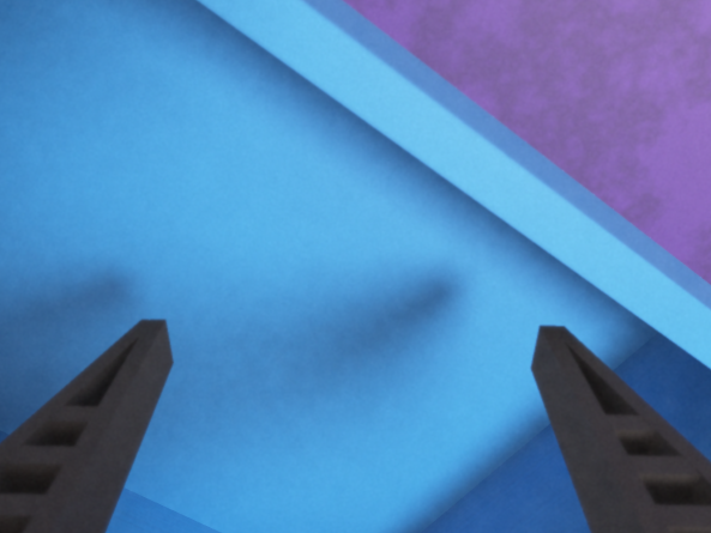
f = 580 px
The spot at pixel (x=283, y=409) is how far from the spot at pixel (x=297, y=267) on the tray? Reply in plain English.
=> Straight-line distance, the spot at pixel (x=297, y=267) on the tray to the spot at pixel (x=283, y=409): 43 mm.
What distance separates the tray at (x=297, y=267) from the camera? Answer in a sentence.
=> The camera sees the tray at (x=297, y=267) at a depth of 134 mm.
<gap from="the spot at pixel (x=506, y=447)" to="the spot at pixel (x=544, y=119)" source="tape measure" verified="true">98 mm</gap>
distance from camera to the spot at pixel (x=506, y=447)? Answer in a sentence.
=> The spot at pixel (x=506, y=447) sits 175 mm from the camera.
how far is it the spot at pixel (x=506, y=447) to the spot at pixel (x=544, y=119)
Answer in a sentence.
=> Going straight from the spot at pixel (x=506, y=447) to the spot at pixel (x=544, y=119) covers 98 mm.
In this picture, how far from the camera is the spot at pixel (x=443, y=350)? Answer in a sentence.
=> The camera depth at the spot at pixel (x=443, y=350) is 158 mm.
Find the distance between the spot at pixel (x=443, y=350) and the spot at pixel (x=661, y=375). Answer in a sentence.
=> The 3D distance between the spot at pixel (x=443, y=350) and the spot at pixel (x=661, y=375) comes to 54 mm.
